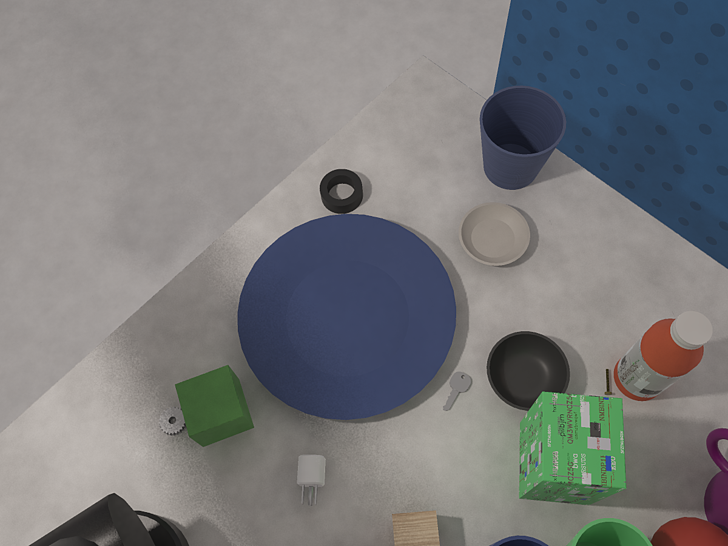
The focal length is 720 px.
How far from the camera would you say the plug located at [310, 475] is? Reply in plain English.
It's roughly 27.2 inches from the lens.

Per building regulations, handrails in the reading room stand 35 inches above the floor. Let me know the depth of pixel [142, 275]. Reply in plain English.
Its depth is about 69.7 inches.

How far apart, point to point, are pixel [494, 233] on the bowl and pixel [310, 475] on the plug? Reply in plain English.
My estimate is 13.1 inches.

